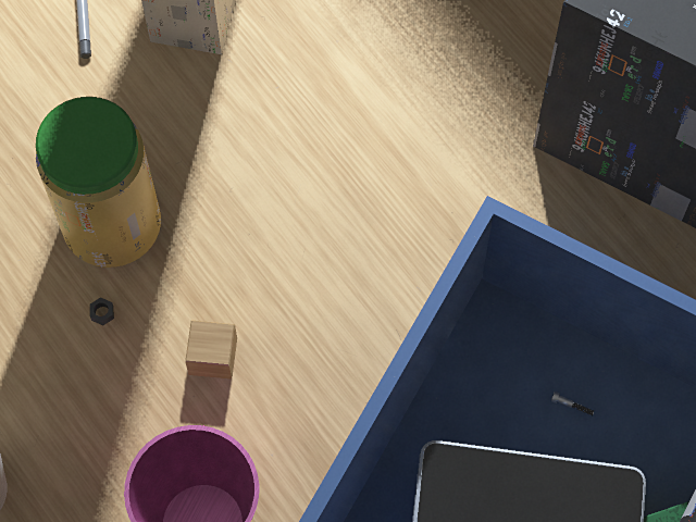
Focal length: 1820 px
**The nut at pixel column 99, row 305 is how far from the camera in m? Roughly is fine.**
1.28 m

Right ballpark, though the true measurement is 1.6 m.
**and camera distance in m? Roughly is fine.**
1.6 m

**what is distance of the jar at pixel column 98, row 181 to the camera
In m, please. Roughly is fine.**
1.46 m

